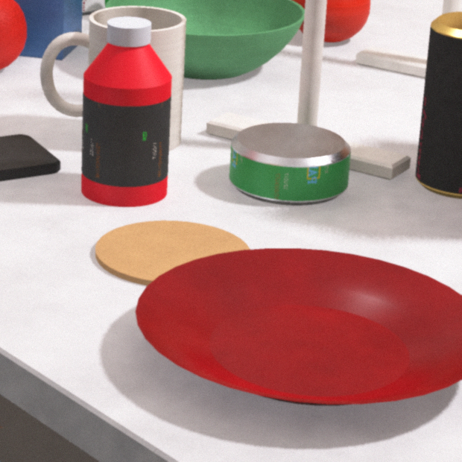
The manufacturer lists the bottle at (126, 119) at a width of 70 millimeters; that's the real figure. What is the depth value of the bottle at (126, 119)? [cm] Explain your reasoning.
Real size = 7.0 cm, as given
Endpoints: (83, 110), (170, 113)
Size in pixels = sqrt((170 - 83)^2 + (113 - 110)^2) = 87 px
Focal length: about 1560 px
Depth = focal length * real size / size in pixels = 1560 * 7.0 / 87 = 125.5 cm
